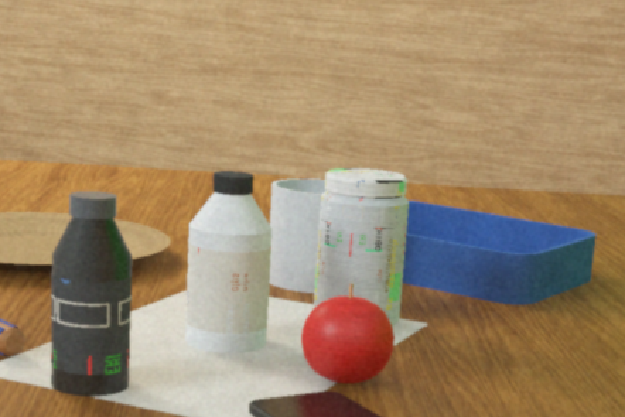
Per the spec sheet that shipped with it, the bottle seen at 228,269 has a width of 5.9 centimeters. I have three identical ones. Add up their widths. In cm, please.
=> 17.7 centimeters
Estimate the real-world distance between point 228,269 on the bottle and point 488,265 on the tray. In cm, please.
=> about 31.7 centimeters
